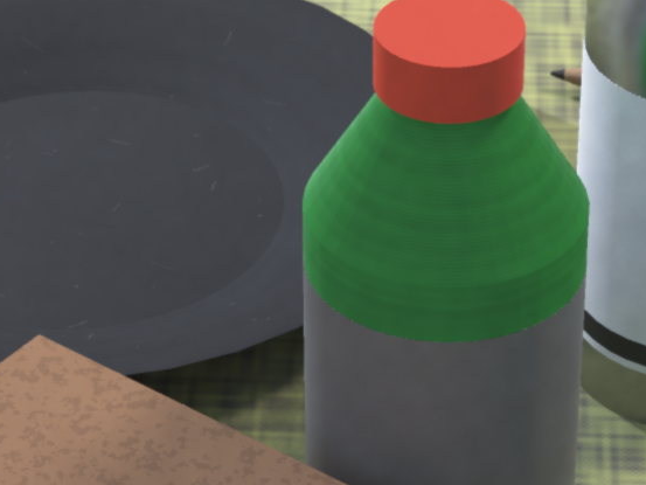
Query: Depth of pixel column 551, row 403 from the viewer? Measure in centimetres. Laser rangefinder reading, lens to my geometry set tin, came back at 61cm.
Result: 61
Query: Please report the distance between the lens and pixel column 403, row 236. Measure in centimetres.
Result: 58.2
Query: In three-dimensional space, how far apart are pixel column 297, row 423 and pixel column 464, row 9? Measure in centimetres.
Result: 14.8
